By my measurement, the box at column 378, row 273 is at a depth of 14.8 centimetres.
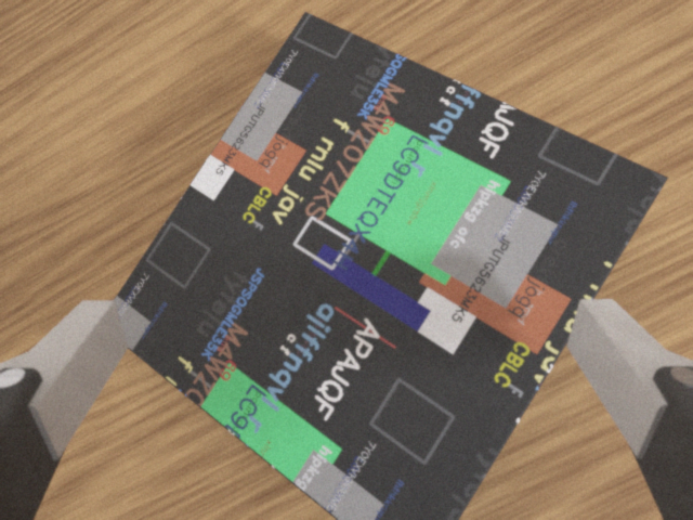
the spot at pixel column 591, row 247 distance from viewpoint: 13.6 centimetres
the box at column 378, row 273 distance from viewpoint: 14.8 centimetres
